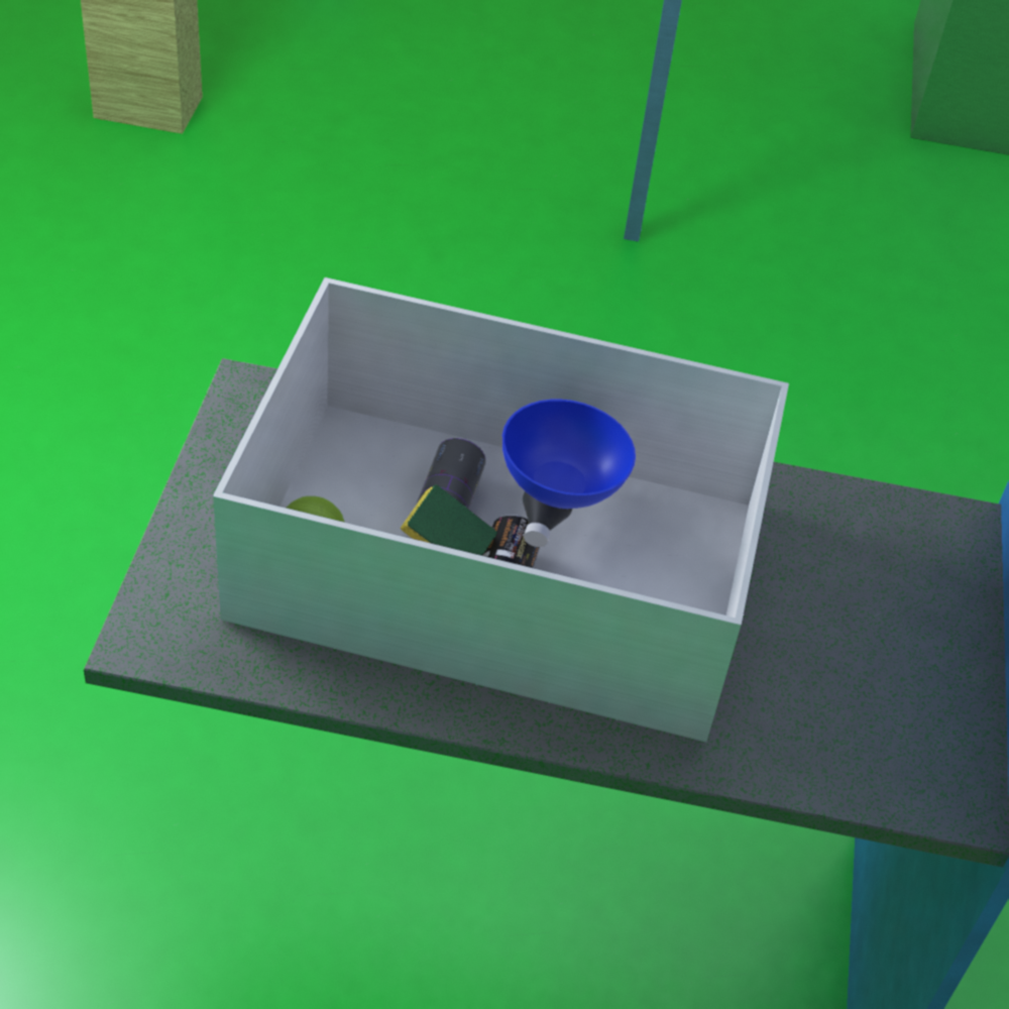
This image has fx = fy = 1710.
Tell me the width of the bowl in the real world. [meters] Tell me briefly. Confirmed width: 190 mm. 0.19 m wide.
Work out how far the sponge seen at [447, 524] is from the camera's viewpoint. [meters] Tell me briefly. The depth is 2.47 m.
